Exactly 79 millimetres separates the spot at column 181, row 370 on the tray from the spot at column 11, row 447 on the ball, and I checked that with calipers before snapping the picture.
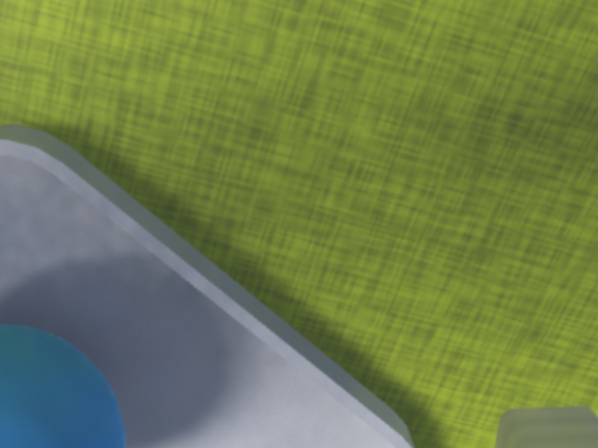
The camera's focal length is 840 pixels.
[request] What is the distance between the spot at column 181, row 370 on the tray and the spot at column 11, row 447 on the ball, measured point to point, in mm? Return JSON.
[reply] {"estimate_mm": 79}
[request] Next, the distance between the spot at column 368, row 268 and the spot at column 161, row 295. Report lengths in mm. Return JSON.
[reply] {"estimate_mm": 67}
